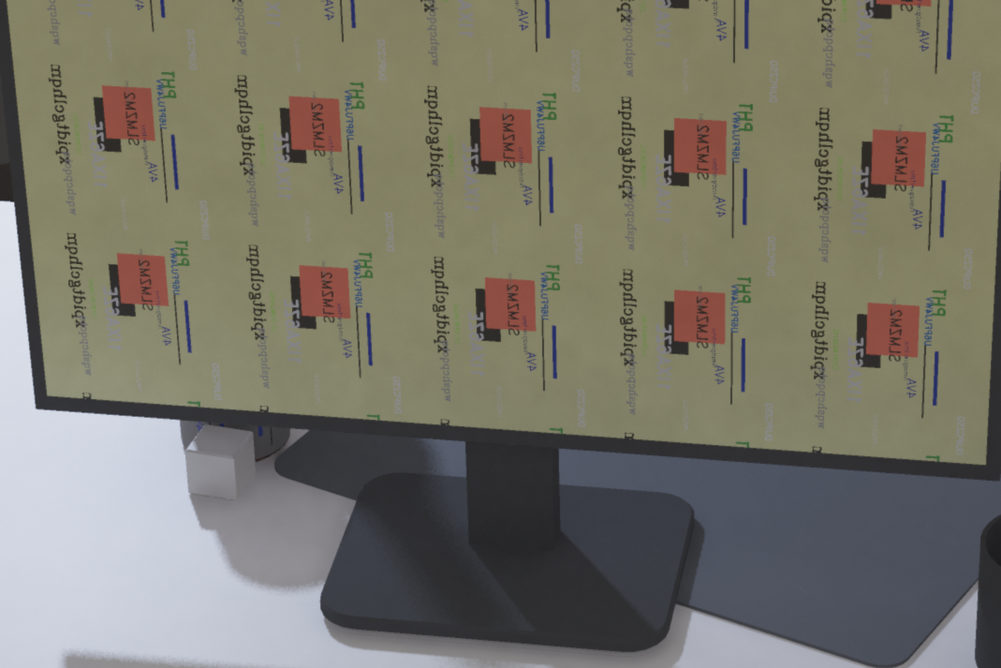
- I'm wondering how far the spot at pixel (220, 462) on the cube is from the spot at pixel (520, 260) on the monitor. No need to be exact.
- 1 foot
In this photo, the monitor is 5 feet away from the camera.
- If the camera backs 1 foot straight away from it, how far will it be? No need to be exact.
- 6 feet
